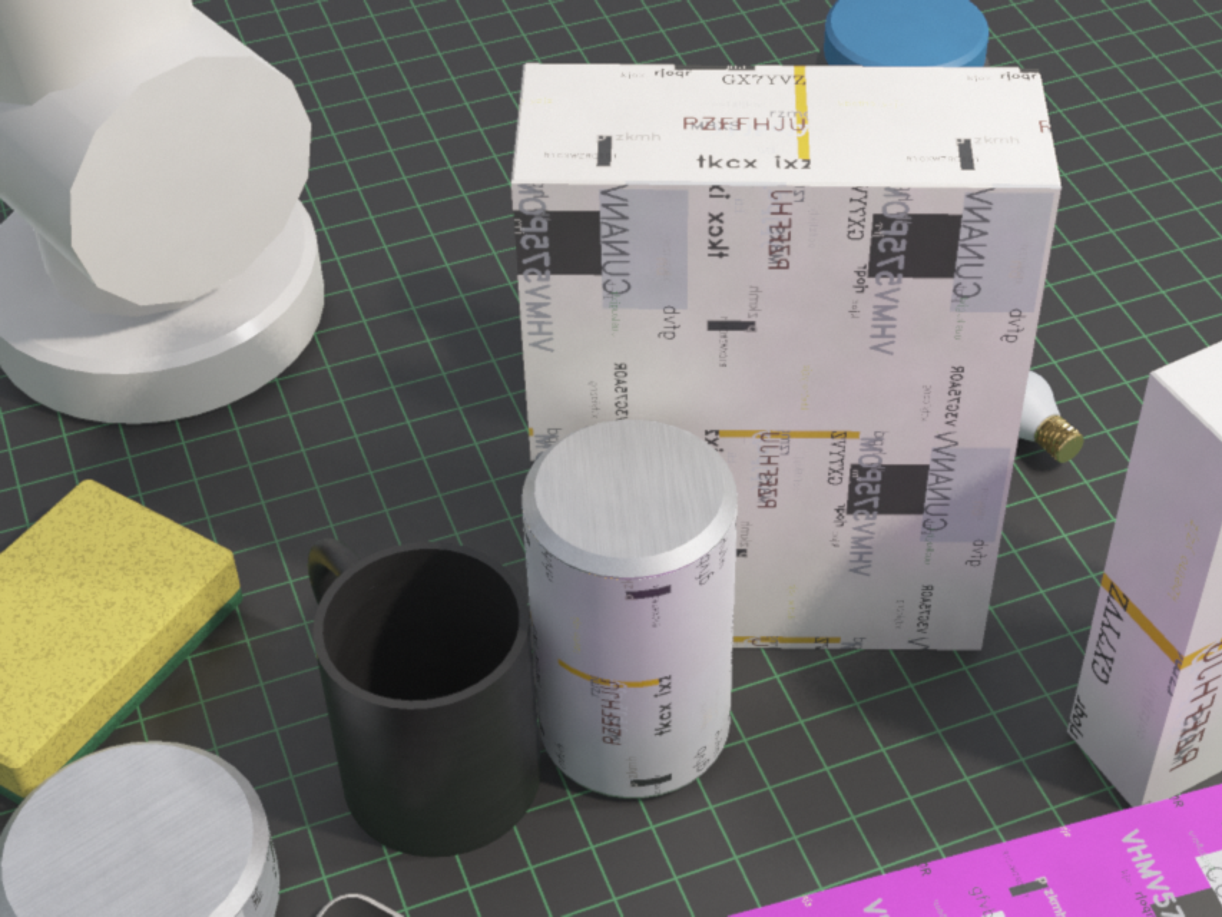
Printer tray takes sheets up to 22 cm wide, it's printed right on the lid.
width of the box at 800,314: 15.7 cm
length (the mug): 10.3 cm
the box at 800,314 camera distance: 62.6 cm
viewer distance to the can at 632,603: 62 cm
